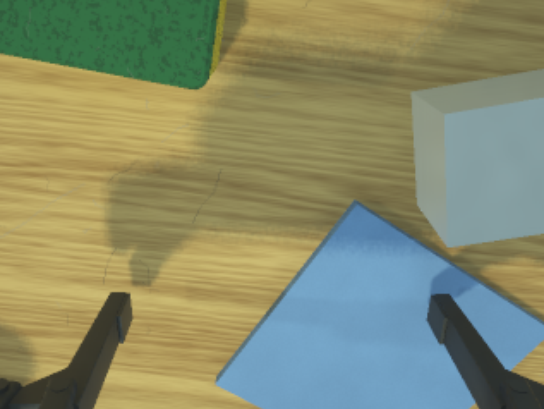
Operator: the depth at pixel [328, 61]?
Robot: about 16 cm
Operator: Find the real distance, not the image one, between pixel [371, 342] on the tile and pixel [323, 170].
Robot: about 6.9 cm
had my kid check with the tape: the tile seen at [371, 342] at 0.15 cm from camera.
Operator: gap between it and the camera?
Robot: 0.15 cm can't be right. It looks like about 19.3 cm.
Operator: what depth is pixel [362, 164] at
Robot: about 17.2 cm
